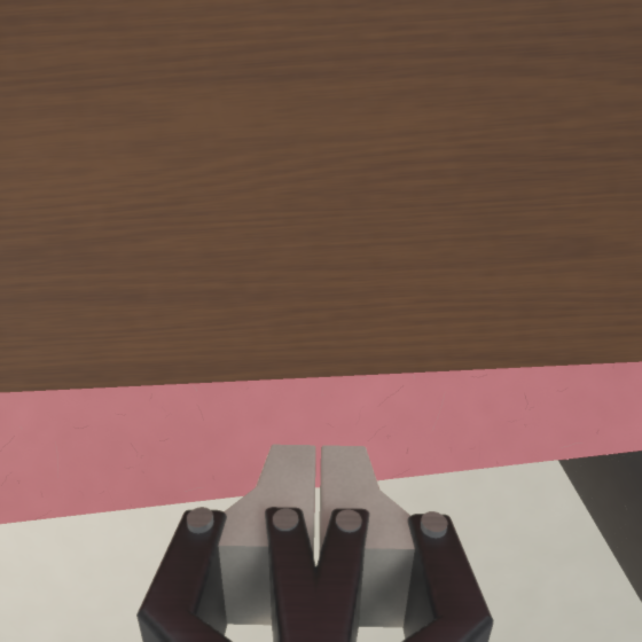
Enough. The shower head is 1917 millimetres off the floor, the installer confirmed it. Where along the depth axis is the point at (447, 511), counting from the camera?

~1517 millimetres.

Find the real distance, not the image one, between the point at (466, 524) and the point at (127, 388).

~1533 millimetres.

